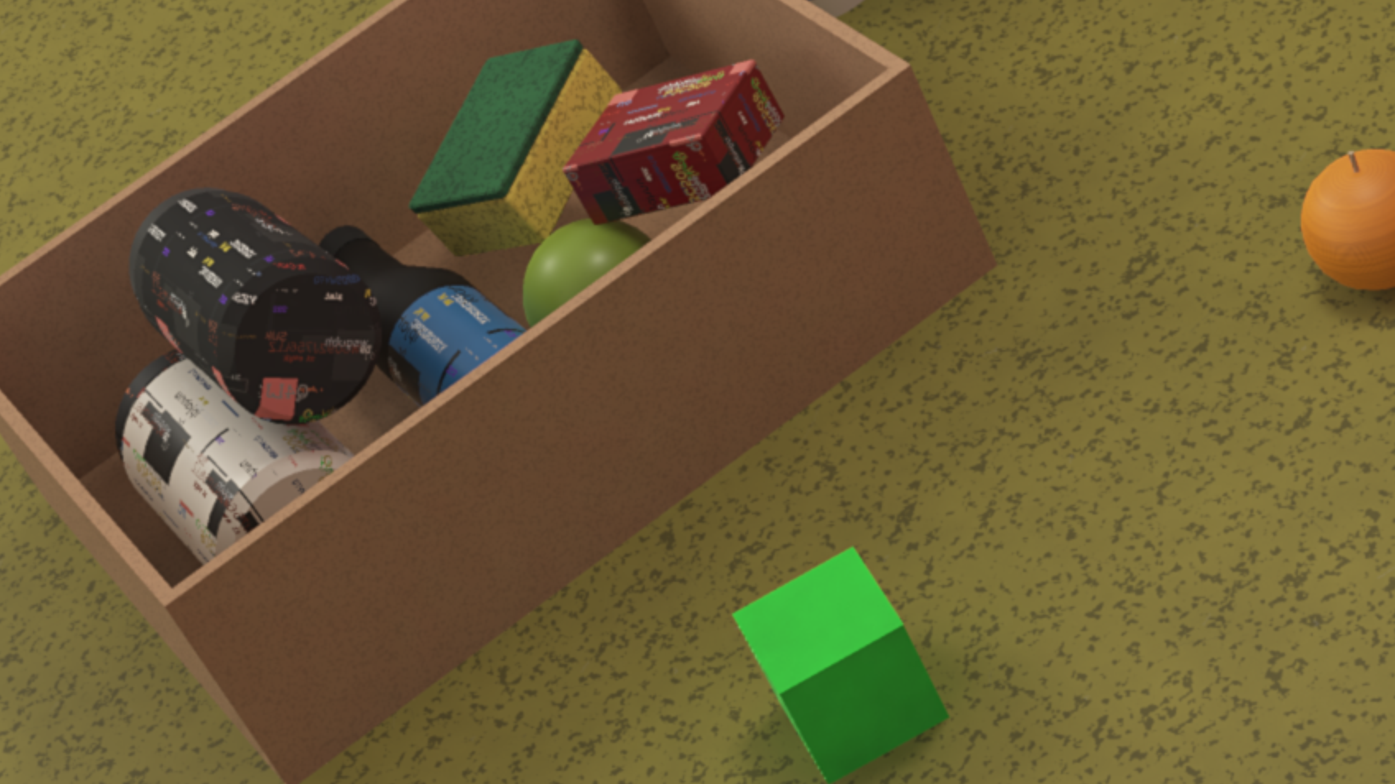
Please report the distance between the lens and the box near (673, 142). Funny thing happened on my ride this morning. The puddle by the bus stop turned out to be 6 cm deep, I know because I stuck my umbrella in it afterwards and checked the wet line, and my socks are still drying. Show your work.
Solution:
Actual size ~ 10.3 cm
Endpoints: (565, 172), (783, 115)
Size in the image = sqrt((783 - 565)**2 + (172 - 115)**2) = 225 px
Focal length ~ 3660 px
Distance = focal length * actual size / size in the image = 3660 * 10.3 / 225 = 167.5 cm
